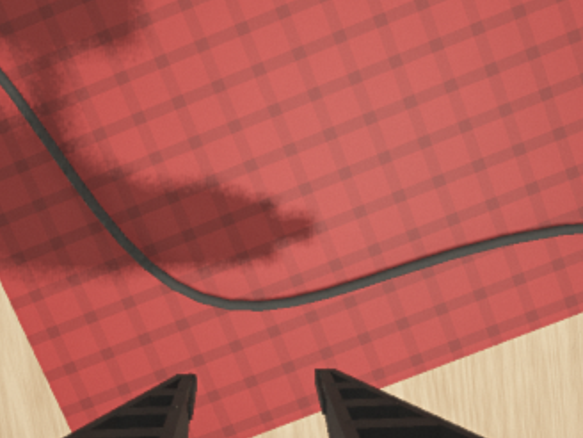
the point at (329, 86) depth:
240 mm
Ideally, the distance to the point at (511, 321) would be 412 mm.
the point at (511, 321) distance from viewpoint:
271 mm
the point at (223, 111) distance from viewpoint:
239 mm
